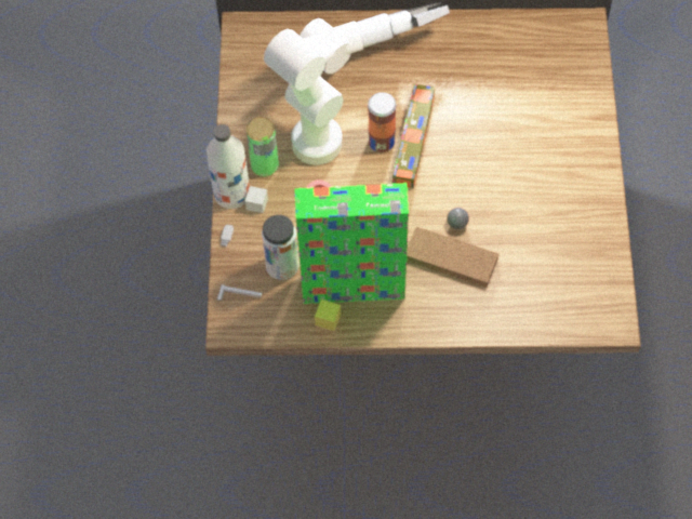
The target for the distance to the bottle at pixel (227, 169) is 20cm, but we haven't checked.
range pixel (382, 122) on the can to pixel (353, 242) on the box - 35cm
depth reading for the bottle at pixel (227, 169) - 273cm
